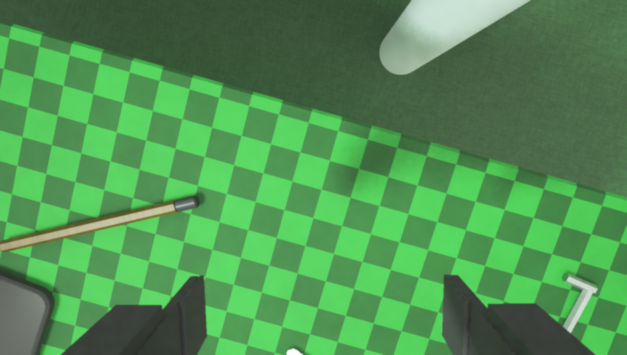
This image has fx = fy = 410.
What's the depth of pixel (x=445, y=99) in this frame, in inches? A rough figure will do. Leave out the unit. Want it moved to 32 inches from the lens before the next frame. 33
